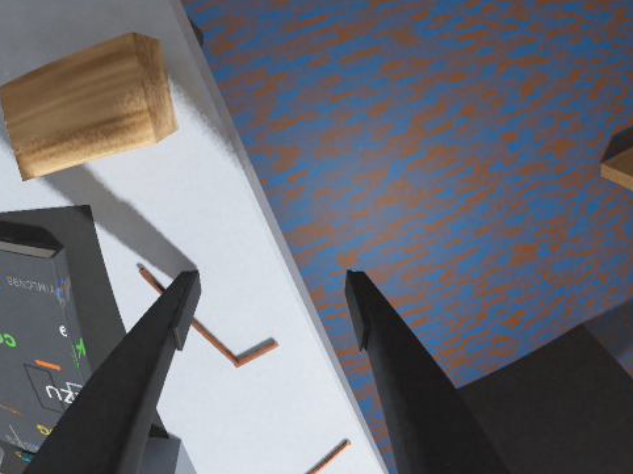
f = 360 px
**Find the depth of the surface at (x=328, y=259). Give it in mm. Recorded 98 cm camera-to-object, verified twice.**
980

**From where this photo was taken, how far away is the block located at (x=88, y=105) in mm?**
66

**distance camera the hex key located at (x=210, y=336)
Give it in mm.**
124

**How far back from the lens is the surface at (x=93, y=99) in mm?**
66

